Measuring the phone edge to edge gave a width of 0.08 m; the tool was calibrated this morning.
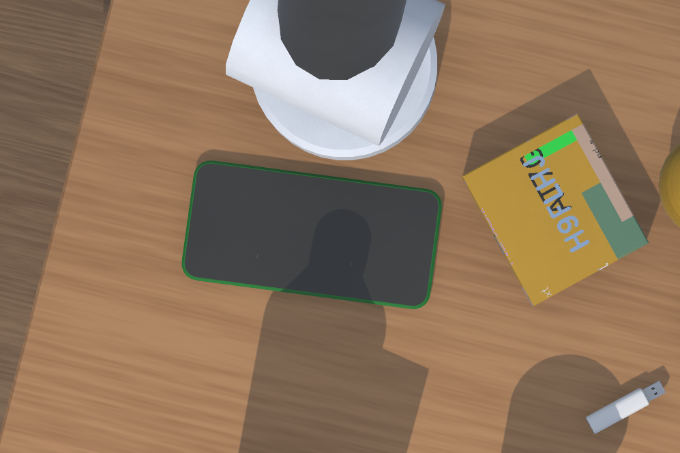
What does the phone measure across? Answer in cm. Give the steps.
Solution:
Physical size = 8.0 cm (given)
Answer: 8.0 cm
